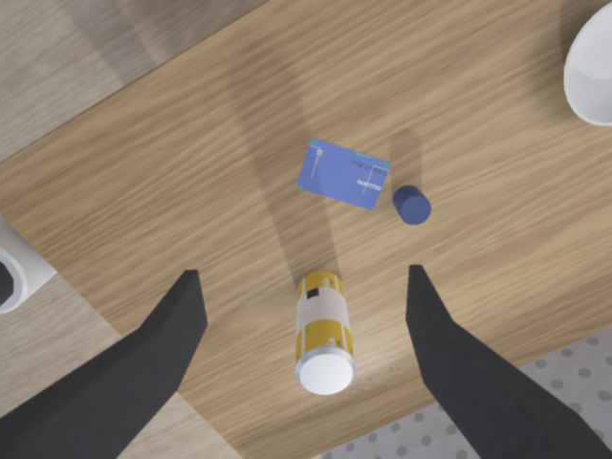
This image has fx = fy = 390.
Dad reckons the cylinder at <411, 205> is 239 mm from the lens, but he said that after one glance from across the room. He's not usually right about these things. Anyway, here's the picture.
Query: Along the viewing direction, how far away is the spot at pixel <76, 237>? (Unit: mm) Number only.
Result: 426
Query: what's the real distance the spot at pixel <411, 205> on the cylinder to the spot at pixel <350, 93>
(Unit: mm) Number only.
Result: 122
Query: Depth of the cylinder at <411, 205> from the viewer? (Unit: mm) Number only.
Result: 374
